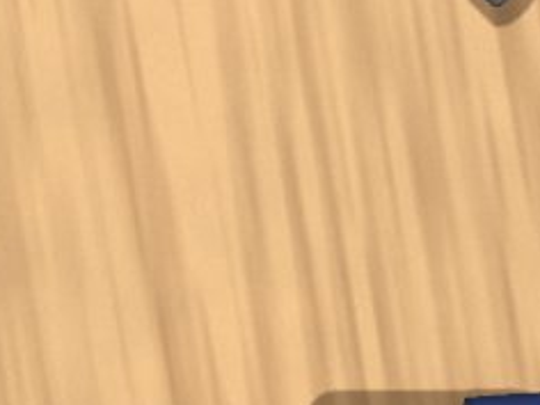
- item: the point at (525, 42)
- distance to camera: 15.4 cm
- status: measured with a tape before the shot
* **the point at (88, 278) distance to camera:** 16.2 cm.
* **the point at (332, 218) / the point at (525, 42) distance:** 5.1 cm.
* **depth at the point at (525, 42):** 15.4 cm.
